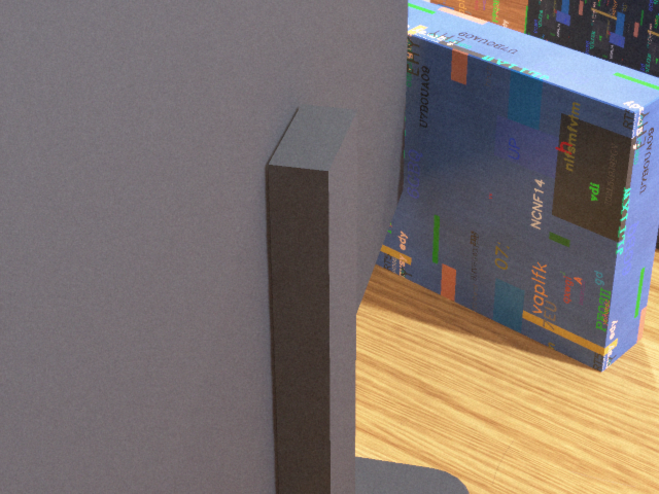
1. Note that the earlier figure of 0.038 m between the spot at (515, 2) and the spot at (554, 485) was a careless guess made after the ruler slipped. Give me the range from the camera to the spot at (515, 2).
Approx. 1.568 m
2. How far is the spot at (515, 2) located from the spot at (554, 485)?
Approx. 0.874 m
